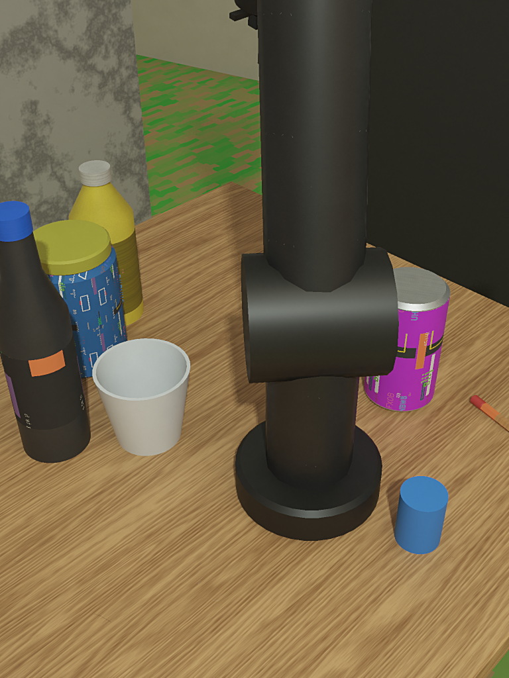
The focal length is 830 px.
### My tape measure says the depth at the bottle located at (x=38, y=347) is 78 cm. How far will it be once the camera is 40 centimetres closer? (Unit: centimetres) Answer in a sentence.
That would be 38 centimetres.

